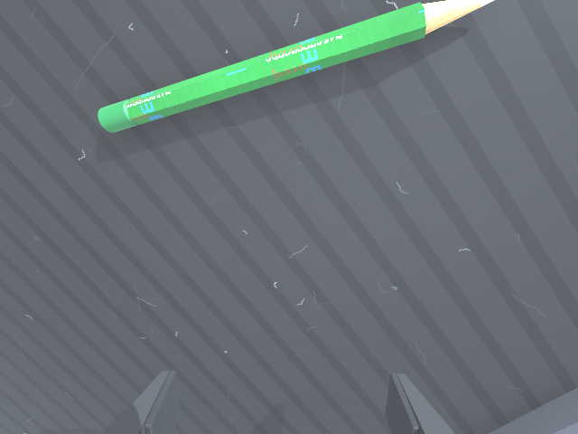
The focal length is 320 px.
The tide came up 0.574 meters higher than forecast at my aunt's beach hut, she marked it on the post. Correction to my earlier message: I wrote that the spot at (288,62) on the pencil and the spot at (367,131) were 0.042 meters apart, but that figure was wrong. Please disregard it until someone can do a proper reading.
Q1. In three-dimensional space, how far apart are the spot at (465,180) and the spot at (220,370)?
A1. 0.137 meters

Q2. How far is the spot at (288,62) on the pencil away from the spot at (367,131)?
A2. 0.033 meters

